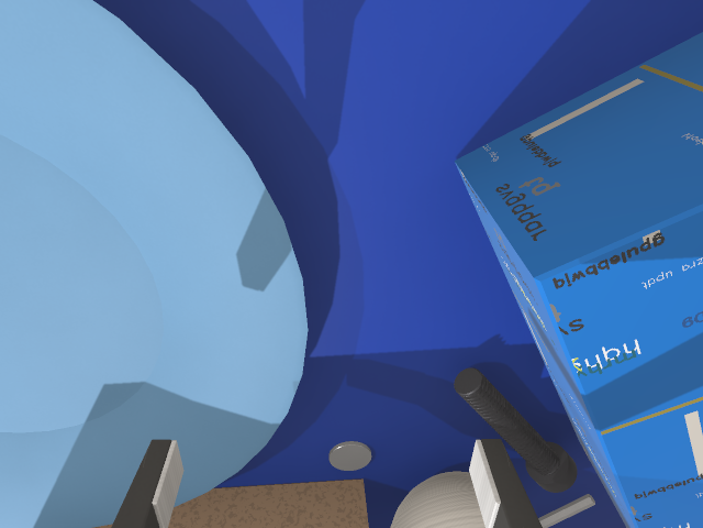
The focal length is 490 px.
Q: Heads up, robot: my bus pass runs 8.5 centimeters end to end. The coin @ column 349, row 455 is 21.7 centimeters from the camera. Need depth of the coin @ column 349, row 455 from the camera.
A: 21.7 centimeters.
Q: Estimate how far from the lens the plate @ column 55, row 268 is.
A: 15 centimeters.
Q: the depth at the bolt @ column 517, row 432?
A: 19.7 centimeters.
